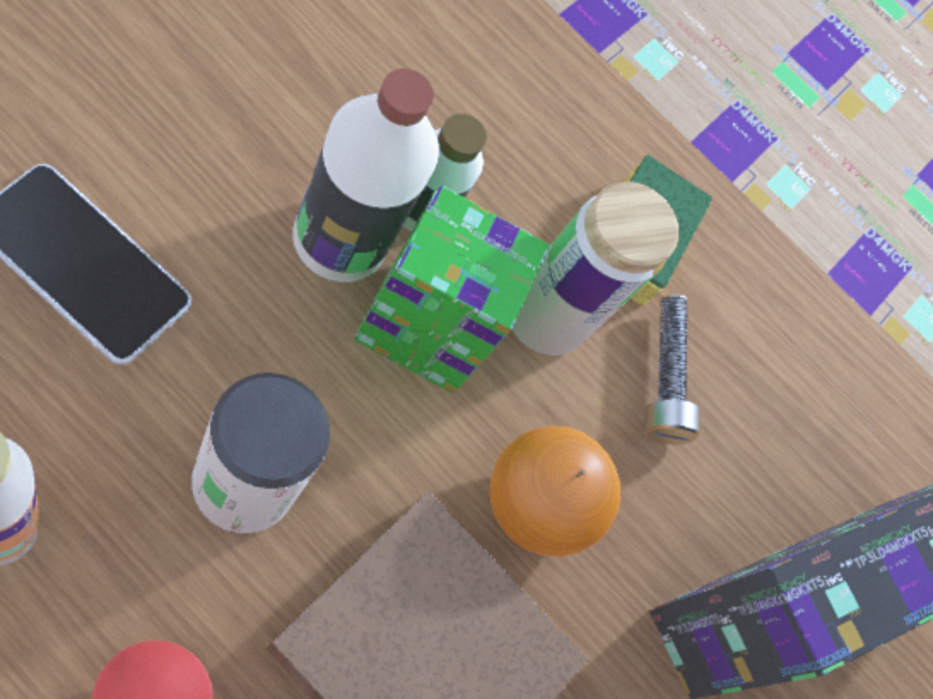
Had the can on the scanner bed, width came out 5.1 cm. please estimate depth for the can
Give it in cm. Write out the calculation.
Physical size = 5.1 cm (your figure)
Edges: (206, 435), (313, 472)
Apparent size = √((313 − 206)² + (472 − 435)²) = 113 px
Focal length ≈ 1170 px
Distance = focal length × physical size / apparent size = 1170 × 5.1 / 113 = 52.8 cm
